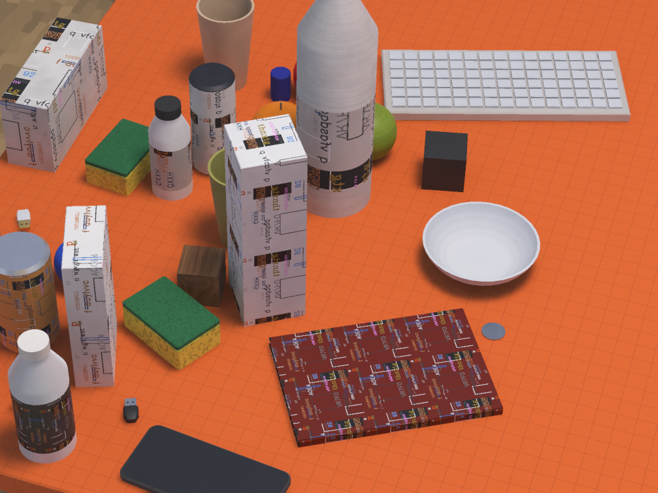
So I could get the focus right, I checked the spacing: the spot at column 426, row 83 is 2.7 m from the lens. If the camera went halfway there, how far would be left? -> 1.35 m.
